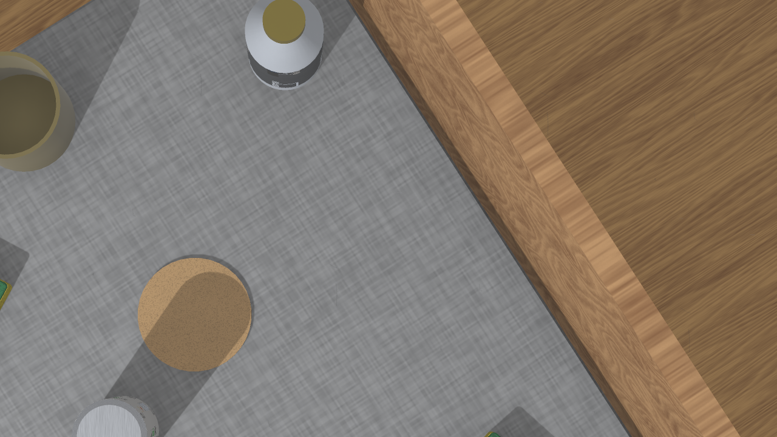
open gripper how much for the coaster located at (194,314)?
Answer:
9 centimeters
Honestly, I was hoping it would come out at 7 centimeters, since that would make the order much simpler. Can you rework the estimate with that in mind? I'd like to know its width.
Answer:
9 centimeters
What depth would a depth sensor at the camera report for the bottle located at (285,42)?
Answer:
148 centimeters
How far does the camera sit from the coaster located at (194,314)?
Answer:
162 centimeters
